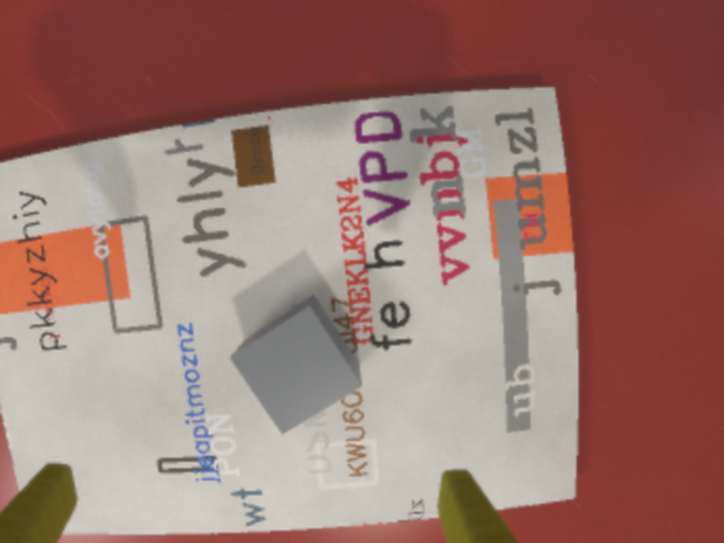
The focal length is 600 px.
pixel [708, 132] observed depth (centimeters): 21
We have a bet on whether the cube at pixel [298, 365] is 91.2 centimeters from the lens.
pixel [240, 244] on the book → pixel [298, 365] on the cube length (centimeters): 4.8
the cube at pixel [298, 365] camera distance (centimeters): 16.9
